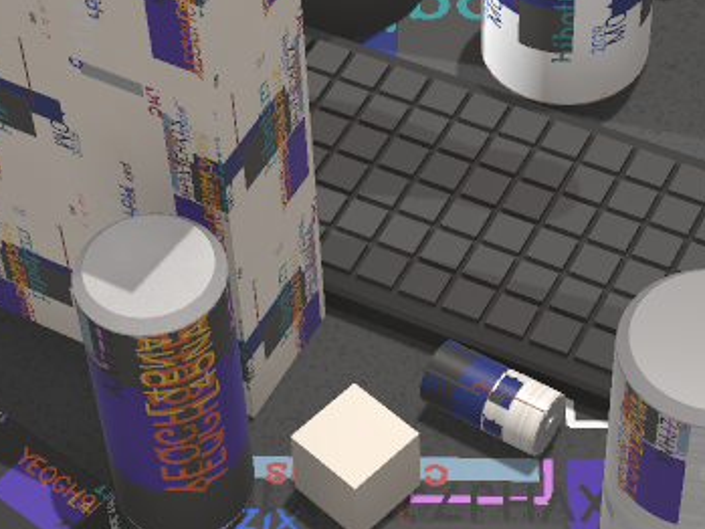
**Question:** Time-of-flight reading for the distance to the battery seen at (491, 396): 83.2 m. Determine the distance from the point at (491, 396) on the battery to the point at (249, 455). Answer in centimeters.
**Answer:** 9.5 centimeters.

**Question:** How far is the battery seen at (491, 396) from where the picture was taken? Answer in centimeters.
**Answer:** I think there's been a mix-up: it looks like 83.2 centimeters, not 83.2 m.

